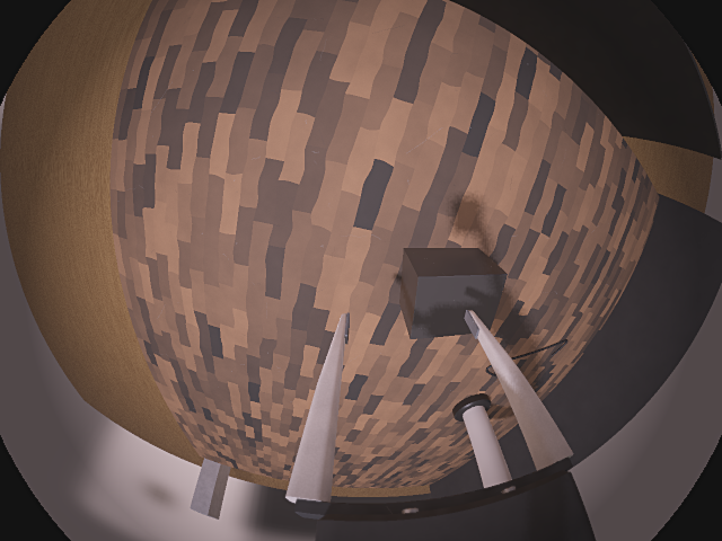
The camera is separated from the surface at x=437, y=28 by 16.9 cm.
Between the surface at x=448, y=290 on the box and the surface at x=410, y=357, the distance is 18.7 cm.
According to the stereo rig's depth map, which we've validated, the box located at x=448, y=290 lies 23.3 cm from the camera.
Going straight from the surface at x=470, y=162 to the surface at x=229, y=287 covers 34.8 cm.
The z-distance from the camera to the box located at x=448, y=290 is 23.3 cm.
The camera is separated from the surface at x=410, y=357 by 37.8 cm.
